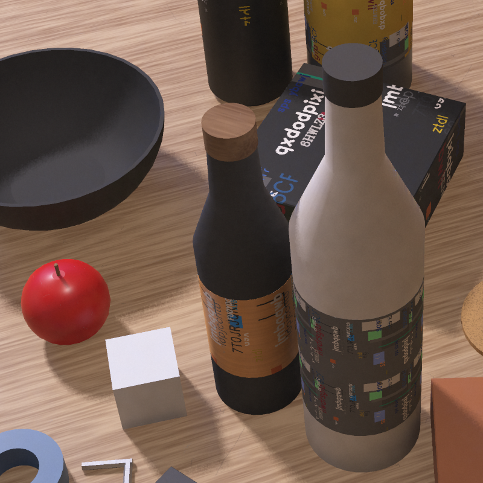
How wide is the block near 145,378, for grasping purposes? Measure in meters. 0.042
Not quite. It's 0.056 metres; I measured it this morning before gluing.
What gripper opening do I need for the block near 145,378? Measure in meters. 0.056
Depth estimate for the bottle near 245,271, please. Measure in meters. 1.008
